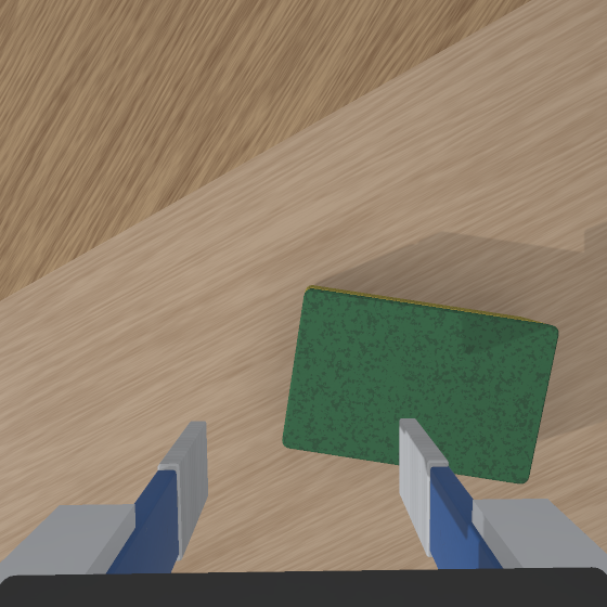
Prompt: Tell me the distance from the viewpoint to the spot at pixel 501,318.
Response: 19.7 cm

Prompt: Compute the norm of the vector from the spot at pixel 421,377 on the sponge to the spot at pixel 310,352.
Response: 4.9 cm

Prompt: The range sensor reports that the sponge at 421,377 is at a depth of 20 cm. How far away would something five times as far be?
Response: 100 cm

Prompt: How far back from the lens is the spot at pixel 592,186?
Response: 22.2 cm

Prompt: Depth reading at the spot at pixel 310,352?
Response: 20 cm

